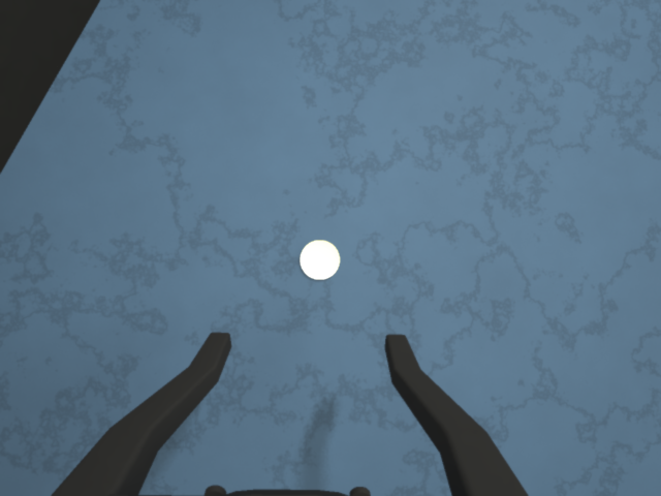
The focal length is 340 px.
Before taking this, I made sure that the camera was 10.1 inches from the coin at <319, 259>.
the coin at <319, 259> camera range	10.1 inches
